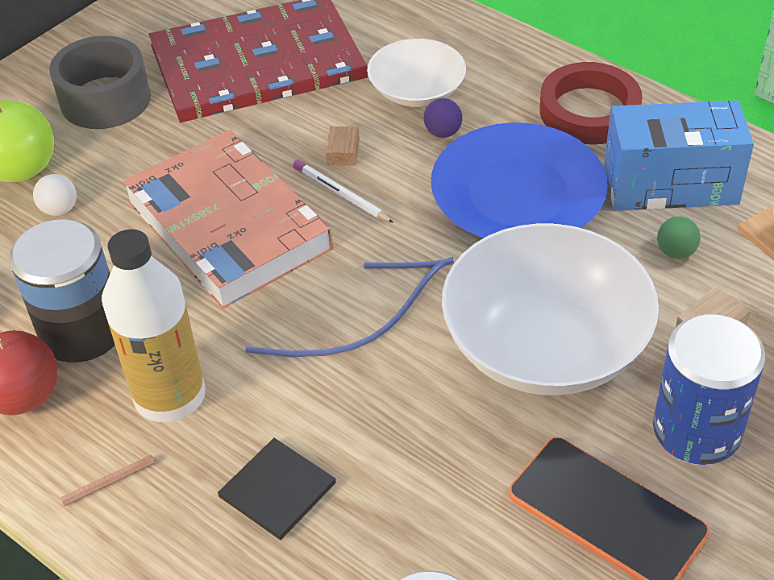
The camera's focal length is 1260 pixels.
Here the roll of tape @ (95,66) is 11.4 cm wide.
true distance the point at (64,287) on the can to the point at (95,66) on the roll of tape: 50.1 cm
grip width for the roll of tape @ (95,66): 11.4 cm
